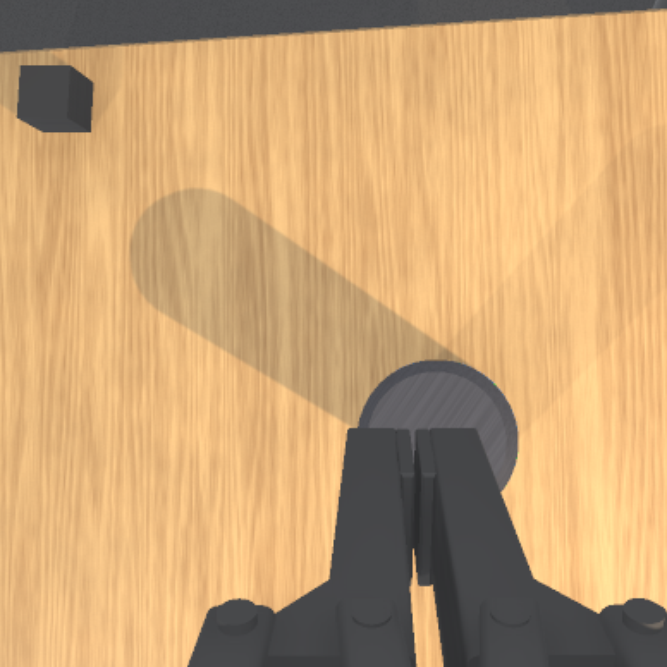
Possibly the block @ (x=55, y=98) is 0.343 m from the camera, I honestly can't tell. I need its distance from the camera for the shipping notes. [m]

That's 0.44 m.

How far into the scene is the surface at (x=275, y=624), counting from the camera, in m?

That's 0.105 m.

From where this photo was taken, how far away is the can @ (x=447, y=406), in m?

Roughly 0.292 m from the viewpoint.

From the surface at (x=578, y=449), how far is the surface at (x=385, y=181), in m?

0.156 m

